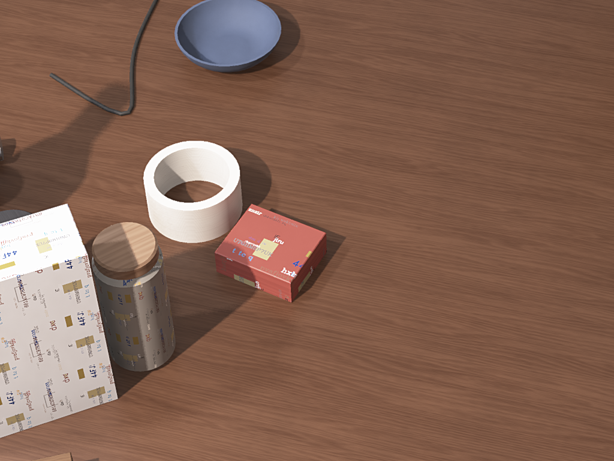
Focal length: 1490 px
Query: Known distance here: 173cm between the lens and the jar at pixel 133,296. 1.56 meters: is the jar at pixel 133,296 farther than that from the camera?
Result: Yes.
